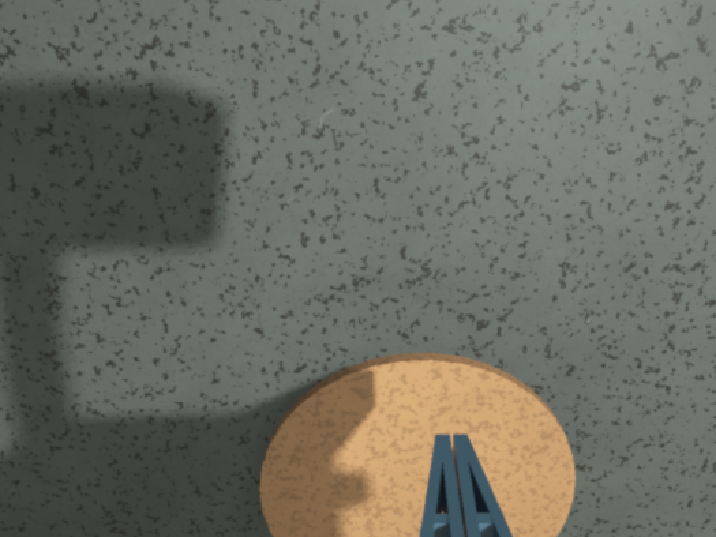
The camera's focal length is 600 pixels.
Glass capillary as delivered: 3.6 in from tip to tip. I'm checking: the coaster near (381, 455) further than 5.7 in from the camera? Yes
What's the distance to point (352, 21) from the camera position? 5.5 in
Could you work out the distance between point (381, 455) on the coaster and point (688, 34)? 5.5 in
